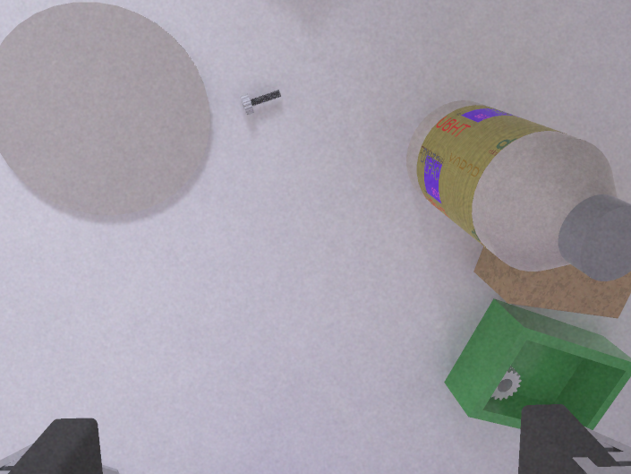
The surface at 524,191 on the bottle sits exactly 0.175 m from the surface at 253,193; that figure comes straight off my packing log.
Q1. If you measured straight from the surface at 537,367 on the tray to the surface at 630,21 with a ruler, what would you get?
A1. Going straight from the surface at 537,367 on the tray to the surface at 630,21 covers 0.288 m.

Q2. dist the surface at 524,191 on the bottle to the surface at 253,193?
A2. A straight line from the surface at 524,191 on the bottle to the surface at 253,193 would be 0.175 m long.

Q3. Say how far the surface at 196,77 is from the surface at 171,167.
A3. Straight-line distance, the surface at 196,77 to the surface at 171,167: 0.057 m.

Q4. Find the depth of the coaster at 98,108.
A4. The range from the camera to the coaster at 98,108 is 0.323 m.

